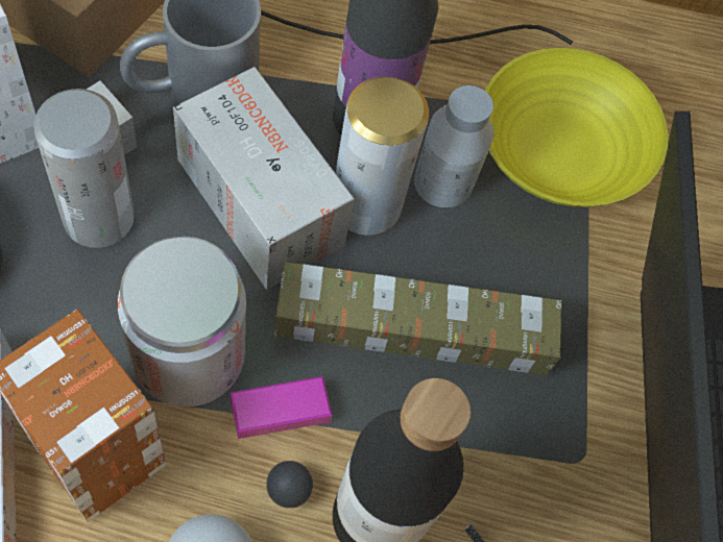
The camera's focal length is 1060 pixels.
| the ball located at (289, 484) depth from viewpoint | 67.7 cm |
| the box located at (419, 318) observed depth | 72.8 cm |
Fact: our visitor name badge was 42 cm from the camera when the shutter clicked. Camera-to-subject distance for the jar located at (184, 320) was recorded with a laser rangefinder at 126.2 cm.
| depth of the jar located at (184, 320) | 126.2 cm |
